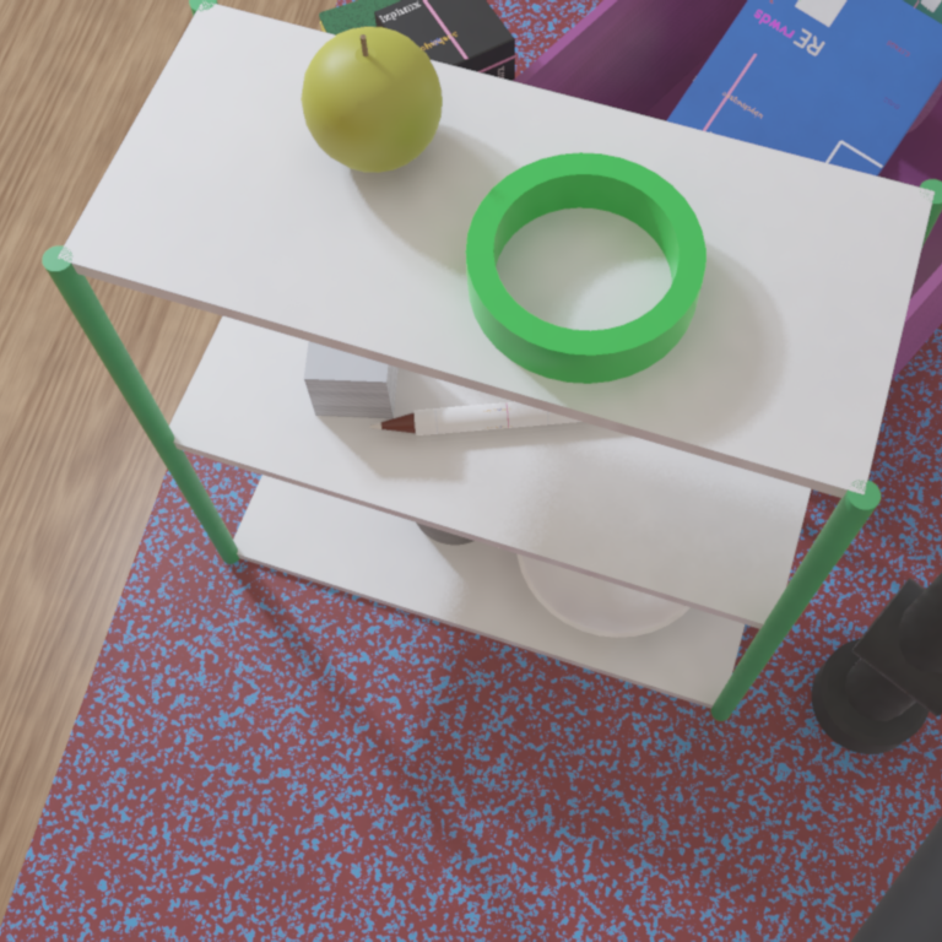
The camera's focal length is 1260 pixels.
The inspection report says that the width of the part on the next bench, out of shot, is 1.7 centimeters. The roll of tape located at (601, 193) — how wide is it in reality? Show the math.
Depth ≈ 51.0 cm
Edges: (466, 268), (704, 268)
Span in the image = 704 − 466 = 238 px
True span = depth × span in the image ÷ focal length = 51.0 × 238 ÷ 1260 = 9.6 cm
